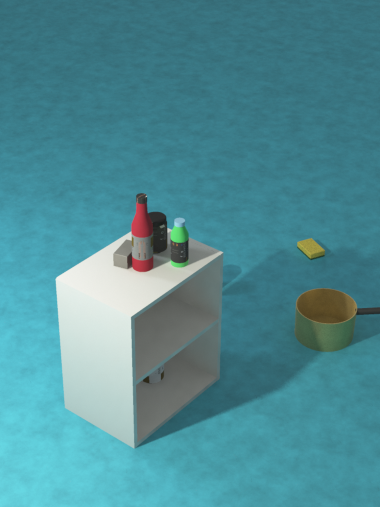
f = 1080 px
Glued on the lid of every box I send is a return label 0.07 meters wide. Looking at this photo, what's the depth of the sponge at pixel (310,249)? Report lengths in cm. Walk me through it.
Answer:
Physical span ≈ 9.9 cm
Opposite edges: (301, 240), (320, 257)
Span in the image = sqrt((320 - 301)^2 + (257 - 240)^2) = 25 px
Depth = focal length * physical span / span in the image = 1080 * 9.9 / 25 = 427.7 cm
